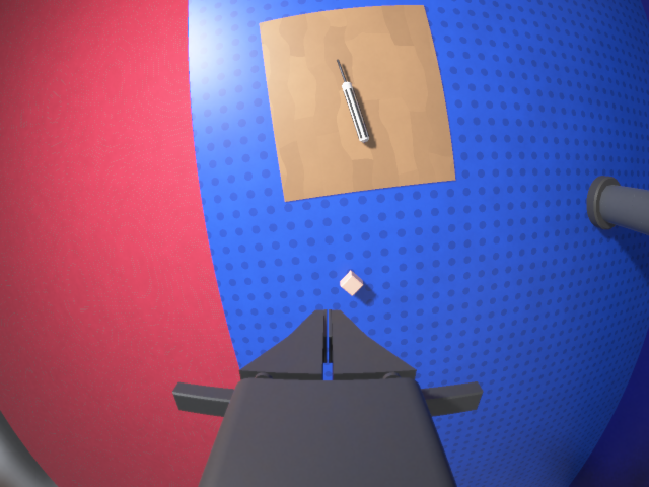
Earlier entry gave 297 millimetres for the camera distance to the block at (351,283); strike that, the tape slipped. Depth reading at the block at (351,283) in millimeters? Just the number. 386
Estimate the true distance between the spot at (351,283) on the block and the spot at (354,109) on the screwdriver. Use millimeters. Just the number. 218
